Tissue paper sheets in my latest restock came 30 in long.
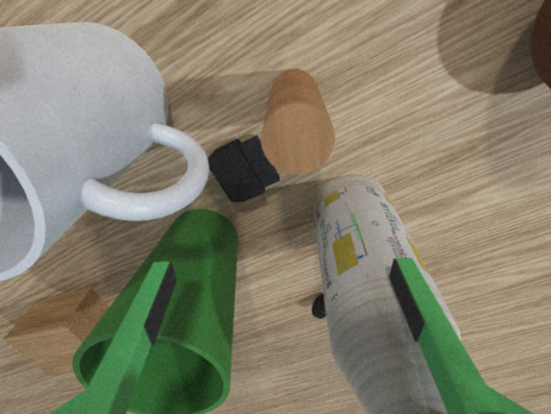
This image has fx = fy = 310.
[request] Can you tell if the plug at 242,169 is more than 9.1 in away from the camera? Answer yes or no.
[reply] no
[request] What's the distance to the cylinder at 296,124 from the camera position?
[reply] 4.4 in
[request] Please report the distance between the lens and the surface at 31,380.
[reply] 13.9 in
